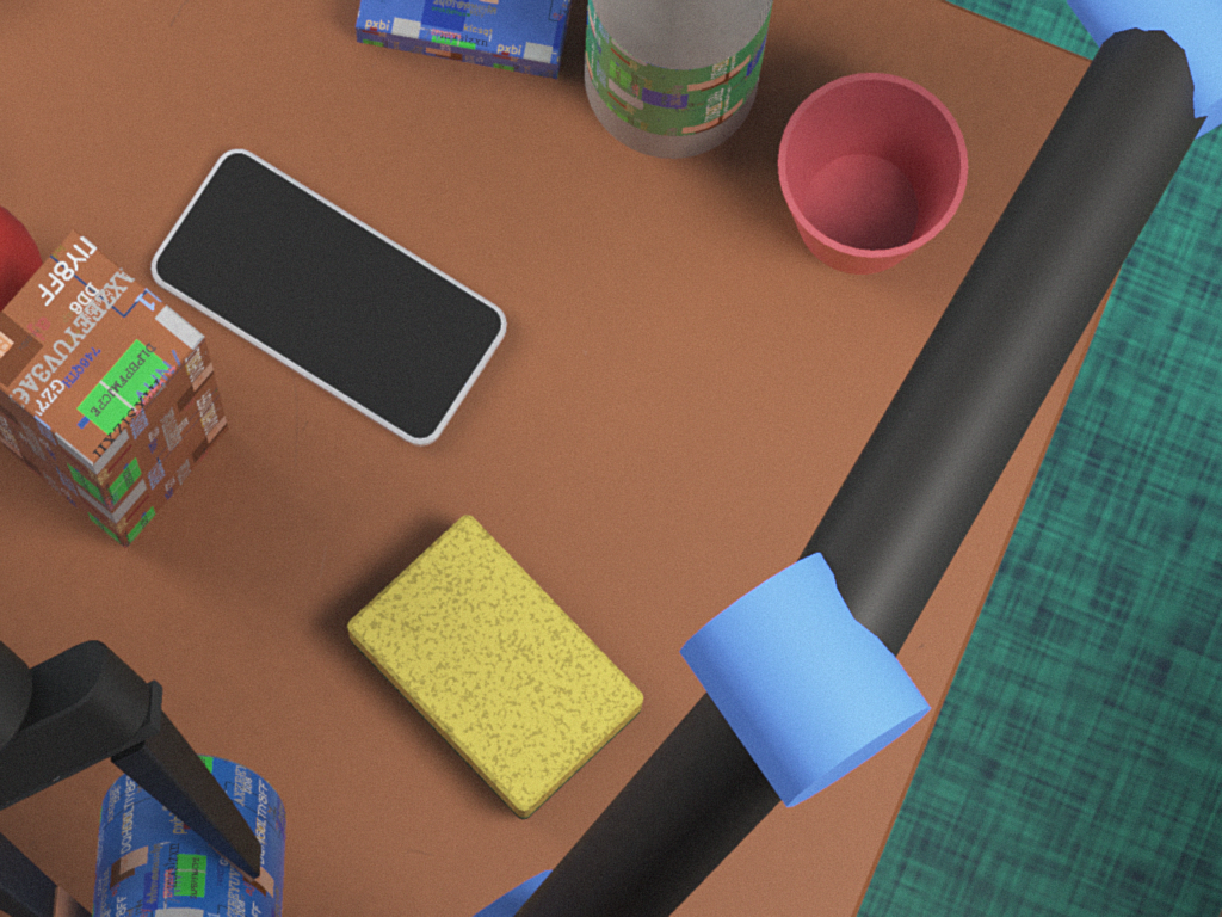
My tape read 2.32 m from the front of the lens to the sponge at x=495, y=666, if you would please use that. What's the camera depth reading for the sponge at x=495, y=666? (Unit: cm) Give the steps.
Distance ≈ 232.0 cm (from the question)
So the depth is 232.0 cm.
